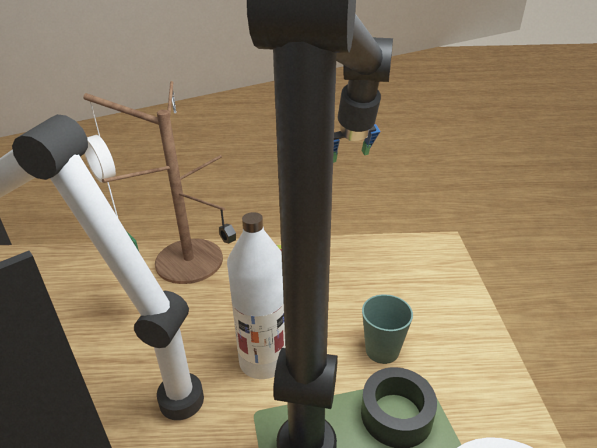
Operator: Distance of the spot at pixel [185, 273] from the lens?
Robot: 42.3in
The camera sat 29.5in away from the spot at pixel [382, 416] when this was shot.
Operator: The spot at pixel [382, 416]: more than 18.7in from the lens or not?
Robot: Yes
